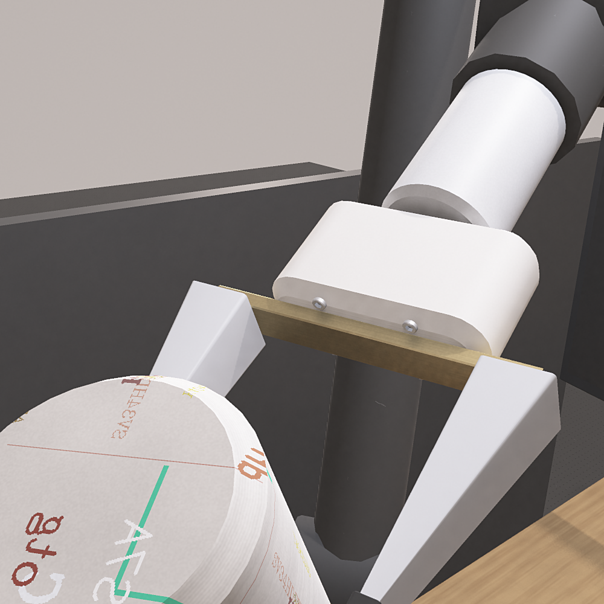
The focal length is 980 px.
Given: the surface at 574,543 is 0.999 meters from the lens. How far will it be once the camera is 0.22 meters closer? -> 0.779 meters
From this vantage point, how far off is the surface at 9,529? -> 0.22 meters
